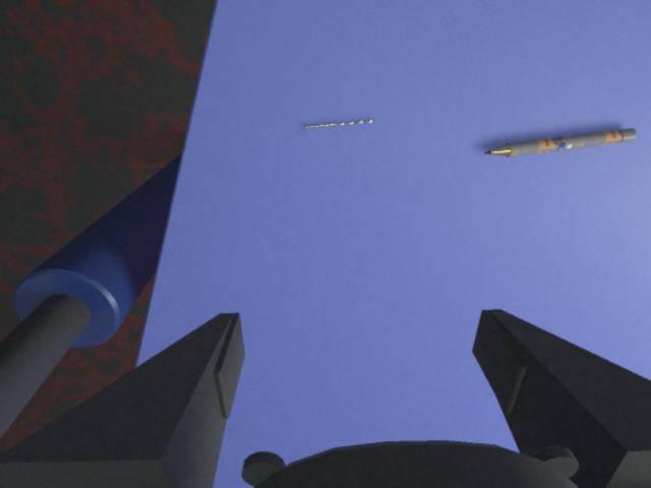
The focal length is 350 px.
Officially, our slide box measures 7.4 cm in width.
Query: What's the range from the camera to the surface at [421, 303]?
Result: 38.2 cm.
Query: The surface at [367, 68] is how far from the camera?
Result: 27.4 cm.
